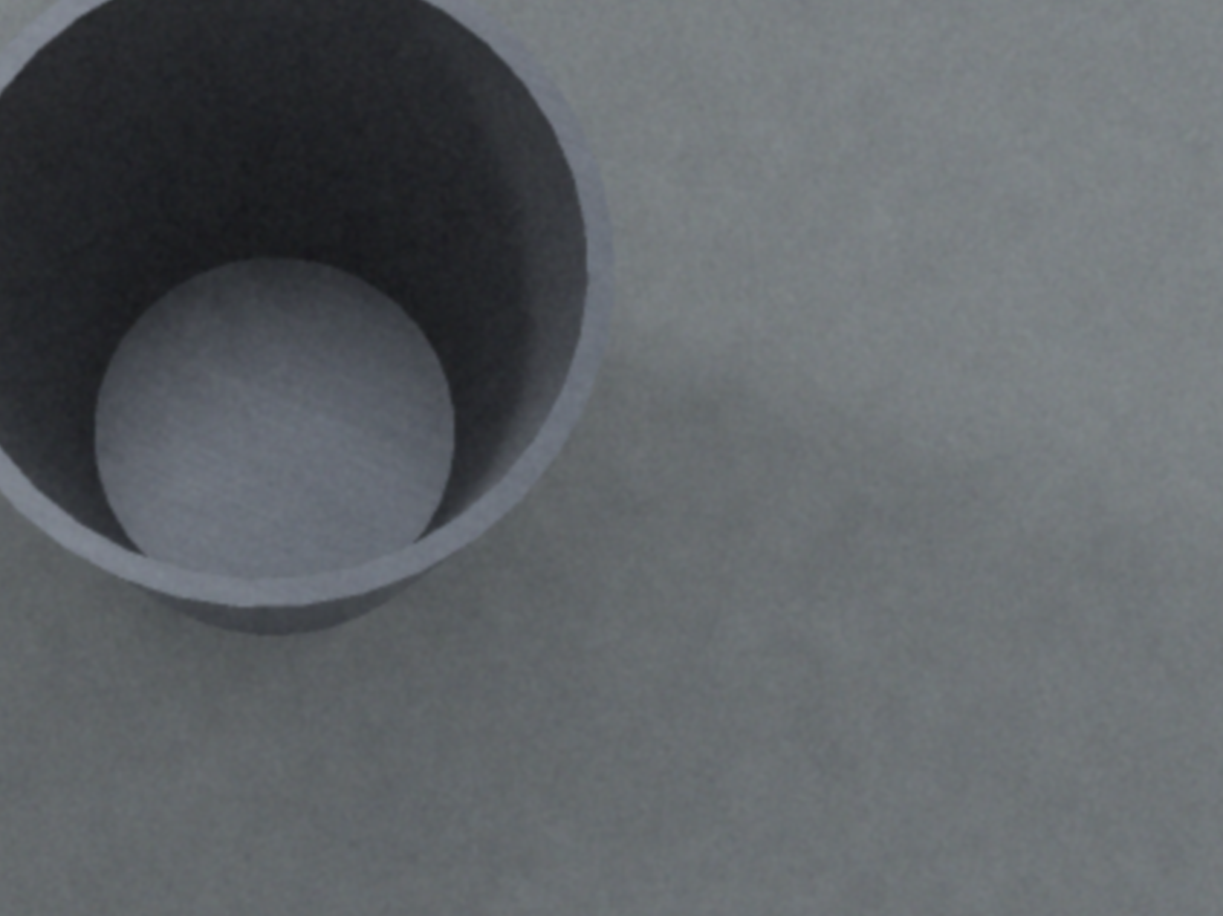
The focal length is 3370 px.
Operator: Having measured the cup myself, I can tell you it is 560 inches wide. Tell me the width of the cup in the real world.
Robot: I think there's been a mix-up: it looks like 3 inches, not 560 inches.
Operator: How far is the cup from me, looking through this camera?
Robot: 18 inches
